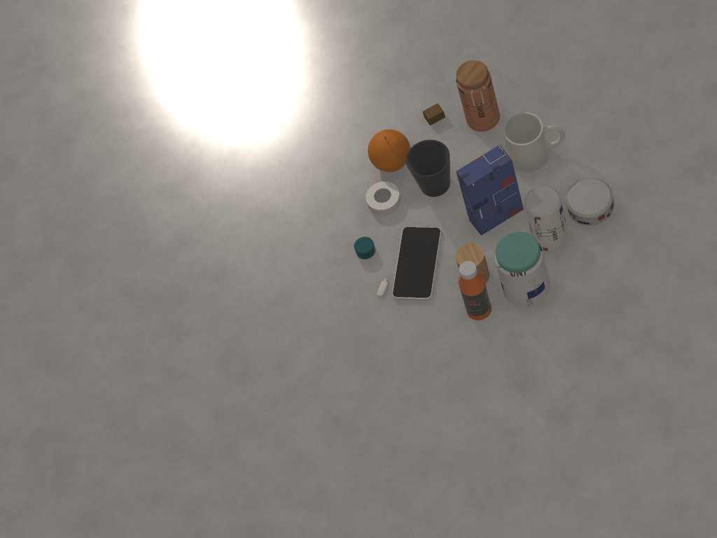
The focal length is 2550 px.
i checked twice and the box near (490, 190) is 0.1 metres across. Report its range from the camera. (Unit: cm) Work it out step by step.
Physical size ≈ 10.0 cm (as stated)
Endpoints: (465, 205), (514, 175)
Apparent size = √((514 − 465)² + (205 − 175)²) = 57 px
Depth = focal length × physical size ÷ apparent size = 2550 × 10.0 ÷ 57 = 447.4 cm
